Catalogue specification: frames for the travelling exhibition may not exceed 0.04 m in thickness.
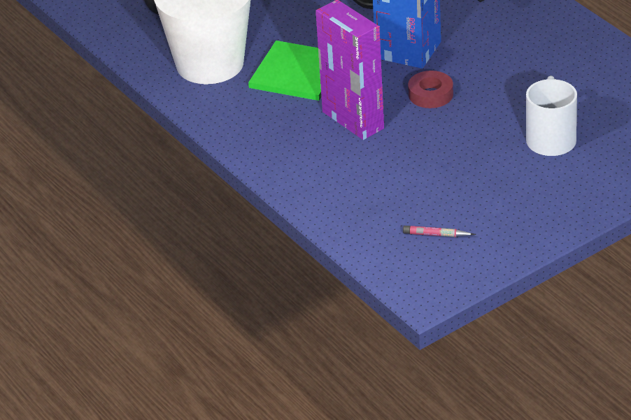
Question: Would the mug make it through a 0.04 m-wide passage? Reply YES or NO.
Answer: NO

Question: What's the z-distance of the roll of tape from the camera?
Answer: Maybe 3.3 m.

